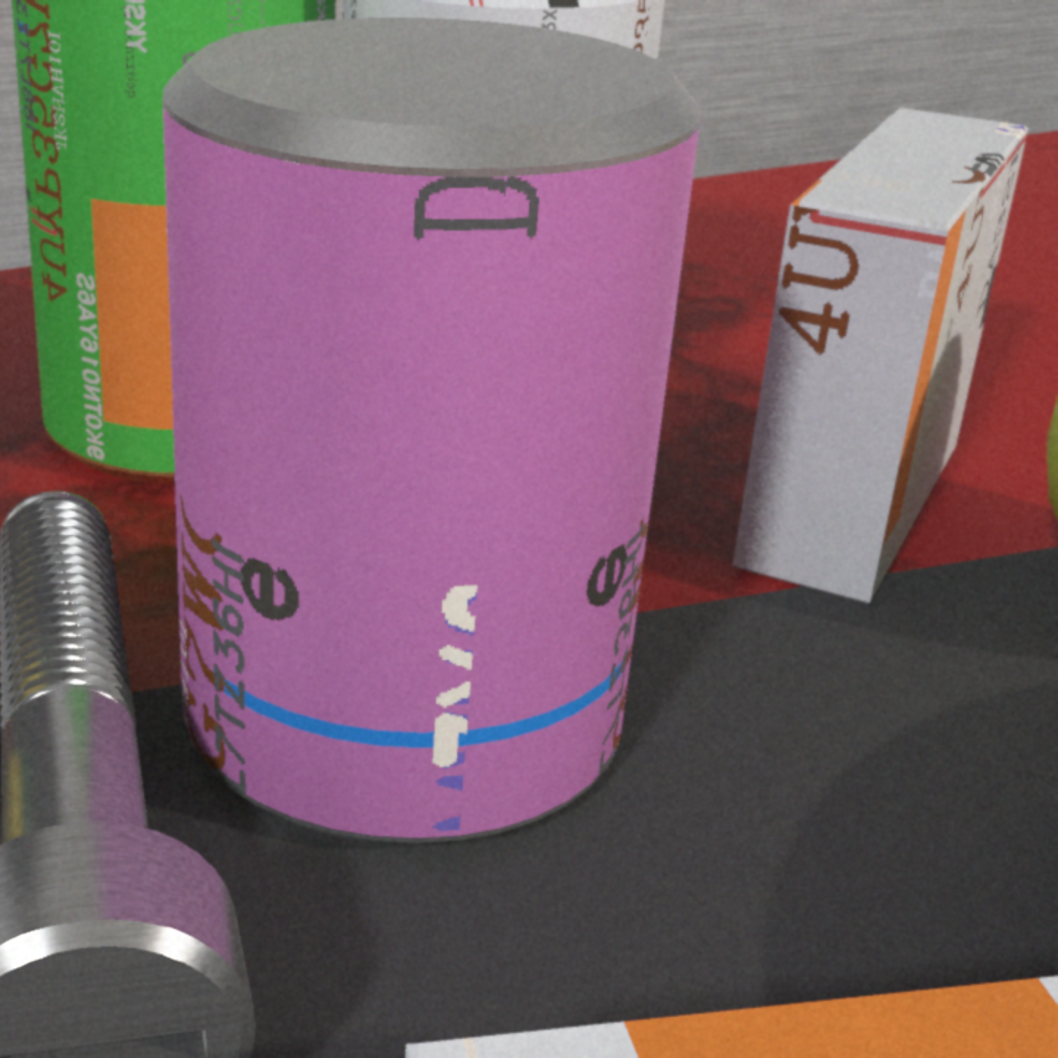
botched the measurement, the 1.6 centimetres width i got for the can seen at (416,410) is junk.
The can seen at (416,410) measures 7 centimetres across.
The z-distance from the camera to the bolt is 17.5 centimetres.
